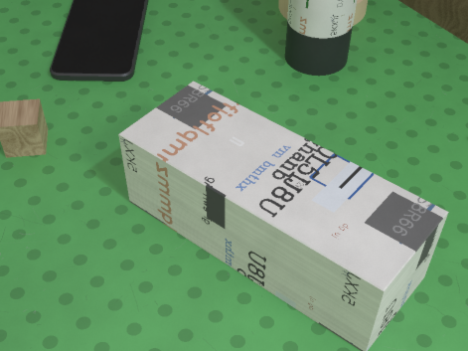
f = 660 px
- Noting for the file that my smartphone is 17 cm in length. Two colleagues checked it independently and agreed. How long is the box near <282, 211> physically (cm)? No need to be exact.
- Approximately 22 cm
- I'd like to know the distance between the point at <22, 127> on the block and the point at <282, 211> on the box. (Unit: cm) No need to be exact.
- Approximately 24 cm
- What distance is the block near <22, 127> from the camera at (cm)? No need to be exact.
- Approximately 52 cm
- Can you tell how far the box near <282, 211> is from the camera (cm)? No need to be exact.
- Approximately 41 cm
